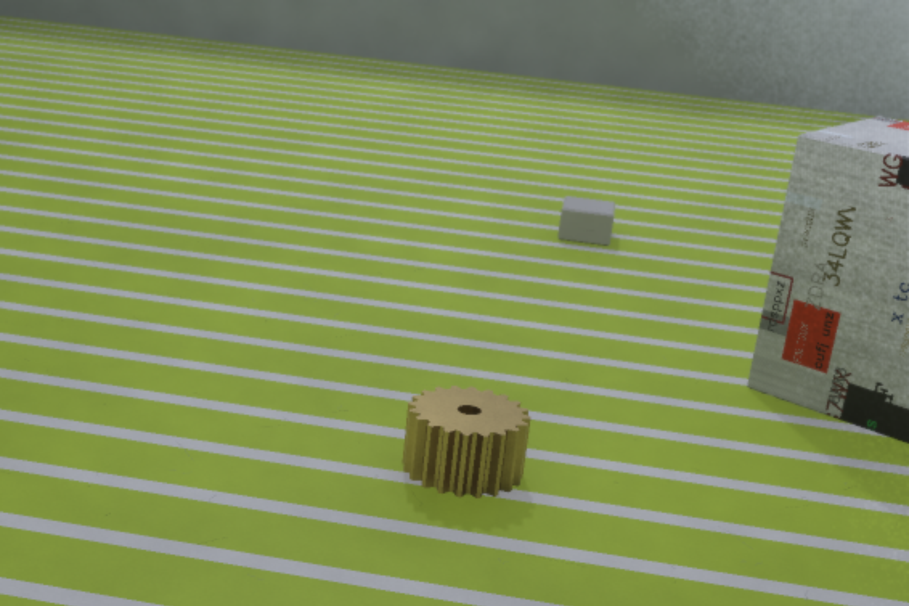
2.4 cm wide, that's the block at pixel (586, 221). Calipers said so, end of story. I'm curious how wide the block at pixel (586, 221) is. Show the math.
Physical span ~ 2.4 cm (your figure)
No estimate is needed, so the answer is 2.4 cm.
